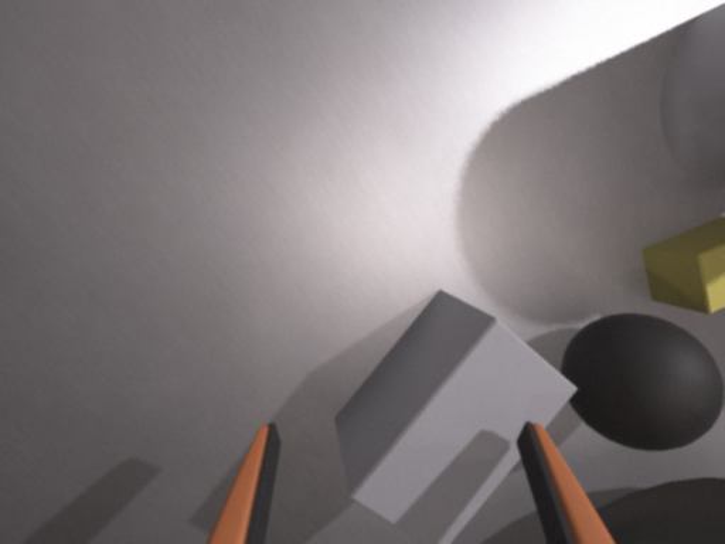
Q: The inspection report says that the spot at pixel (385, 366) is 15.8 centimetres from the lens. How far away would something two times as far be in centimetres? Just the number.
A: 31.6
